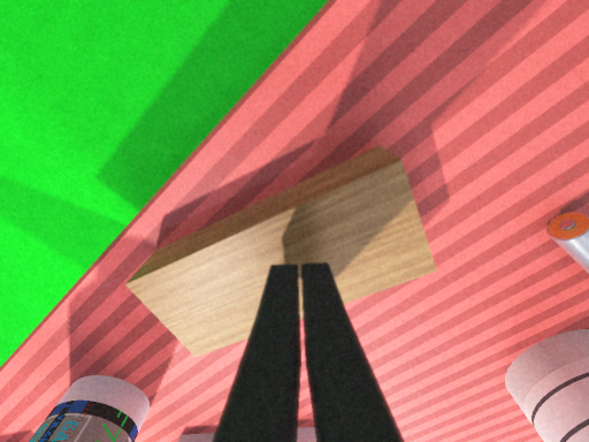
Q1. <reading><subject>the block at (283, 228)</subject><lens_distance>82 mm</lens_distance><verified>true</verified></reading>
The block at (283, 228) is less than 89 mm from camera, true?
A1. Yep

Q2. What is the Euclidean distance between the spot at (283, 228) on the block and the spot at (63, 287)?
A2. 1222 mm

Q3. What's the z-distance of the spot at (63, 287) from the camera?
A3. 954 mm

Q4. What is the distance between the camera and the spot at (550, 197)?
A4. 99 mm

